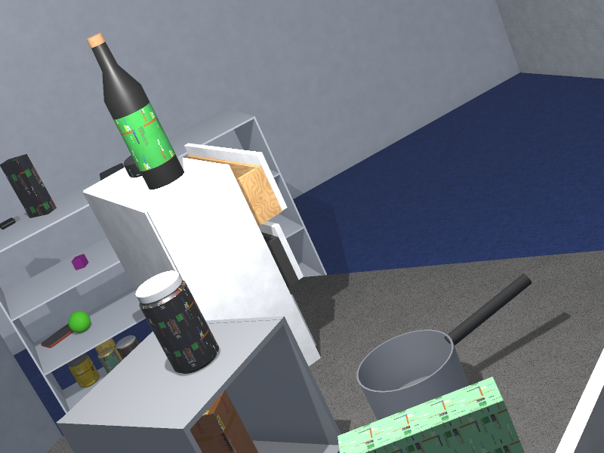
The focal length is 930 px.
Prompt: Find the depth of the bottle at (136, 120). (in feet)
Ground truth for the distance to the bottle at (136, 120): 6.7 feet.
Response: 6.7 feet

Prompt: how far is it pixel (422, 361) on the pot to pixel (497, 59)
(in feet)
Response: 15.4 feet

